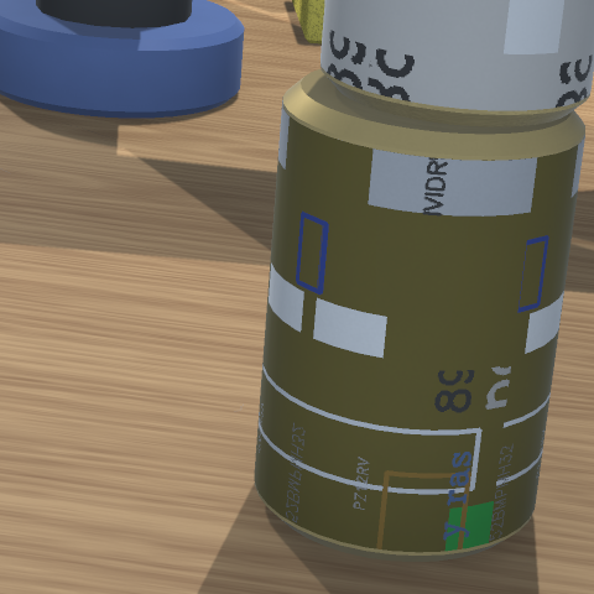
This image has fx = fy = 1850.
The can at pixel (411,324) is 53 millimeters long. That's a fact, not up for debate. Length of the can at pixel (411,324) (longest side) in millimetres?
53 millimeters

